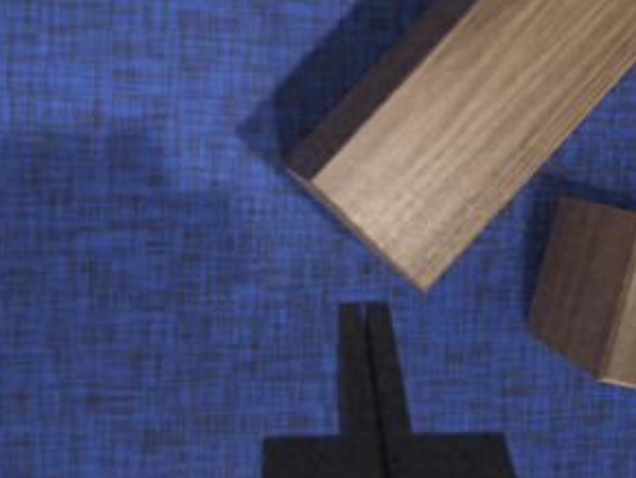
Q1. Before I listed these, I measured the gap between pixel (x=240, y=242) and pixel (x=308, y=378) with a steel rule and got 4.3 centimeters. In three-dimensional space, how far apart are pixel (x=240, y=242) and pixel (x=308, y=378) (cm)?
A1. 4.3 centimetres

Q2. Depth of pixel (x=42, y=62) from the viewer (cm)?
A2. About 17.1 centimetres

